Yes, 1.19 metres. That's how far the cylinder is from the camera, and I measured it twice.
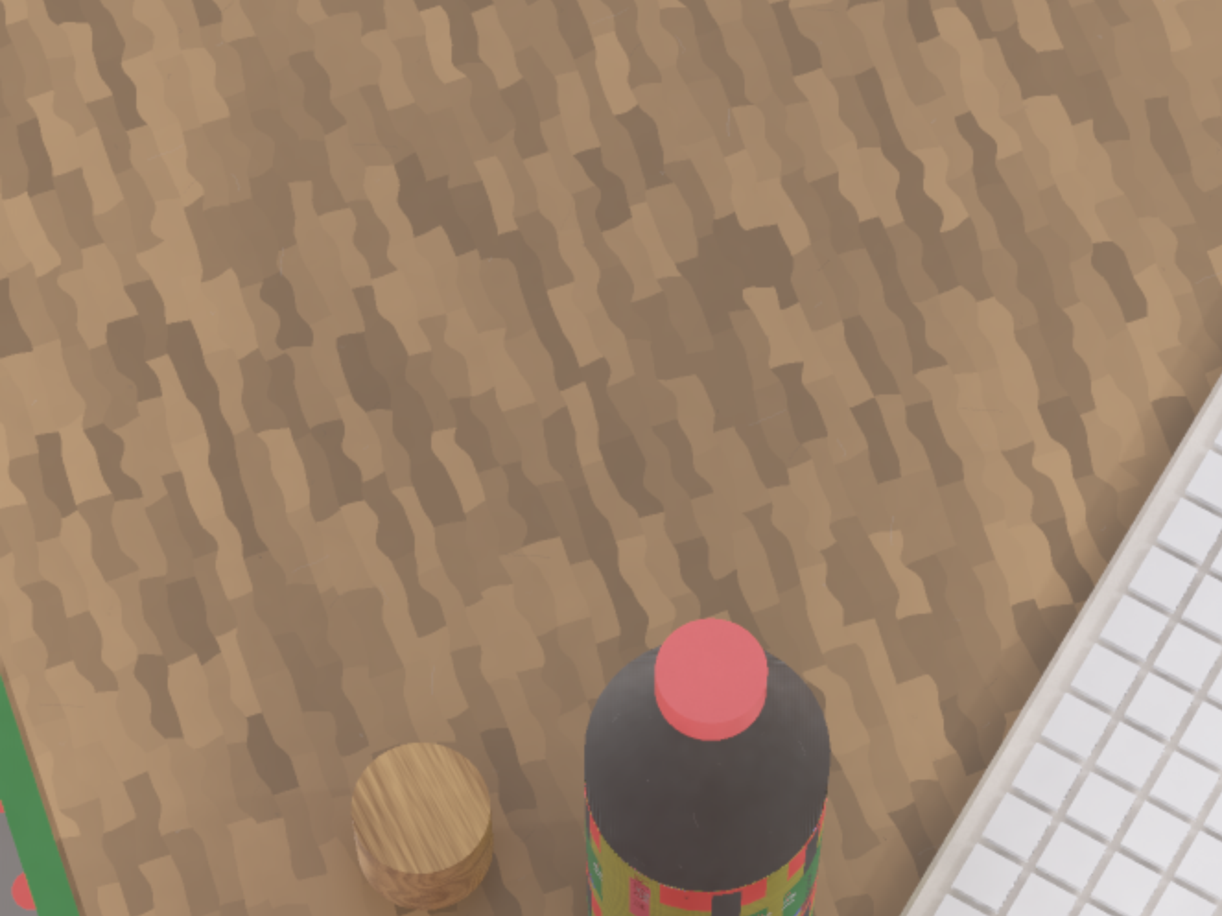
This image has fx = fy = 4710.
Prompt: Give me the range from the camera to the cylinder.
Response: 1.19 metres.

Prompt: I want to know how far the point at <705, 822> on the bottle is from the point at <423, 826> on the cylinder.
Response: 0.13 metres.

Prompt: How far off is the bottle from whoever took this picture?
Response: 1.08 metres.

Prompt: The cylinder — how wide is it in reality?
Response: 0.03 metres.

